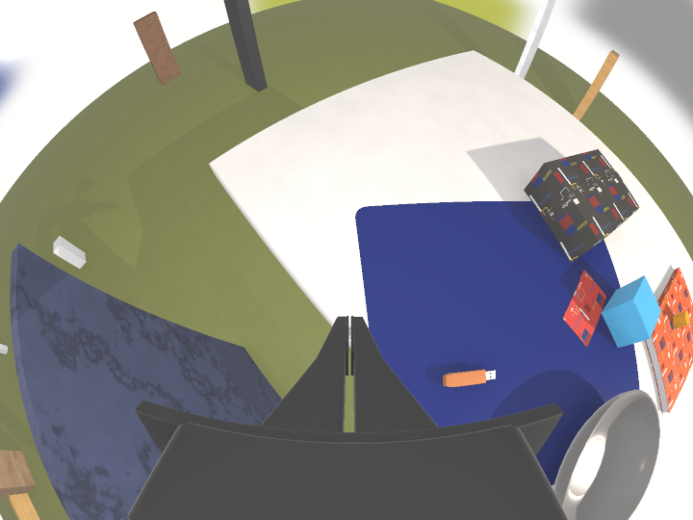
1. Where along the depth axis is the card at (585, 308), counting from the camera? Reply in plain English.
Depth: 0.24 metres.
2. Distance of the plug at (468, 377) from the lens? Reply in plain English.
0.209 metres.
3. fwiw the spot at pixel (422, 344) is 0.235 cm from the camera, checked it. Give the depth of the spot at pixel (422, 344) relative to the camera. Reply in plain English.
Roughly 0.235 metres. The 0.235 cm figure must have the wrong number or unit.
